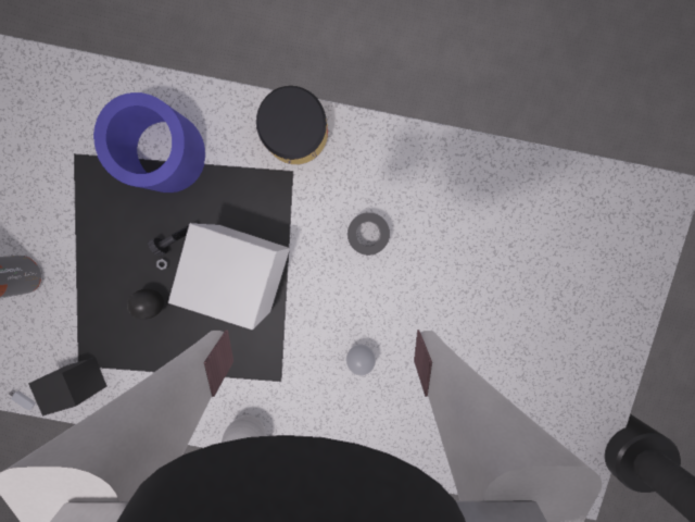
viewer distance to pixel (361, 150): 36.7 cm.
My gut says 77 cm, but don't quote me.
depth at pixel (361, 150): 36.7 cm.
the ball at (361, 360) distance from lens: 35.6 cm.
